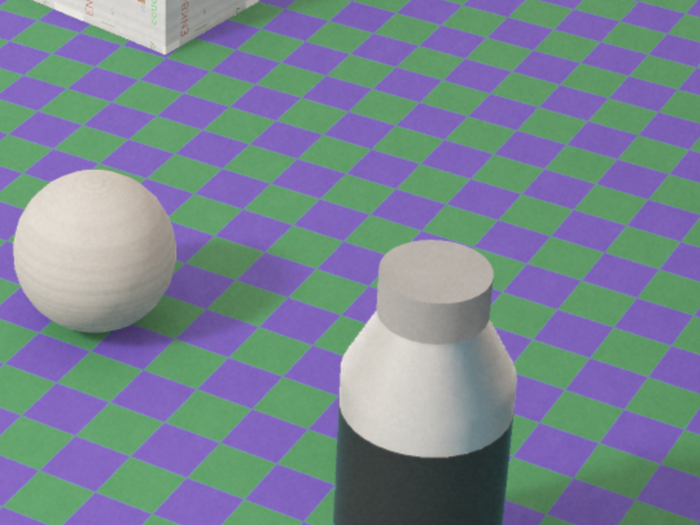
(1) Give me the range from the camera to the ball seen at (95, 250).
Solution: The camera is 76.5 cm from the ball seen at (95, 250).
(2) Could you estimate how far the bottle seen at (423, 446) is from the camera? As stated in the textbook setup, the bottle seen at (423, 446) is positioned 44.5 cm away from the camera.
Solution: Based on your figure, 44.5 cm.
